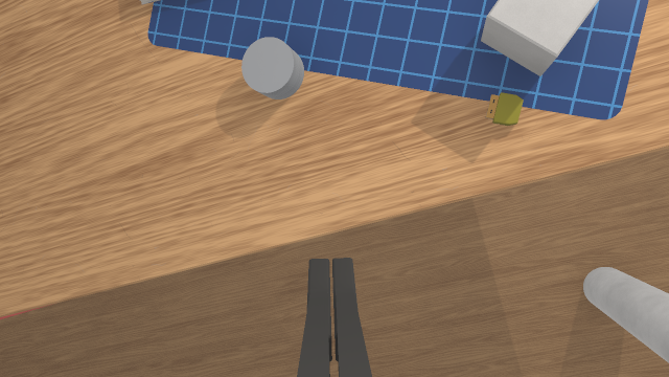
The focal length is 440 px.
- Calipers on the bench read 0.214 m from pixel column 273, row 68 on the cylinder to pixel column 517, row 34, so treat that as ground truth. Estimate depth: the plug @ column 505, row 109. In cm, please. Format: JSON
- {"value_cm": 38.7}
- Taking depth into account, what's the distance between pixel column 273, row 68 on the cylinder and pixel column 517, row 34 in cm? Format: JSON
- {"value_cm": 21.4}
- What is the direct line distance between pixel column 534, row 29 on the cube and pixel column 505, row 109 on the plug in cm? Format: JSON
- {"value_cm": 7.3}
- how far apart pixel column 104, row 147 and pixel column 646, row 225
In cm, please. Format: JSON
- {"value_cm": 111.1}
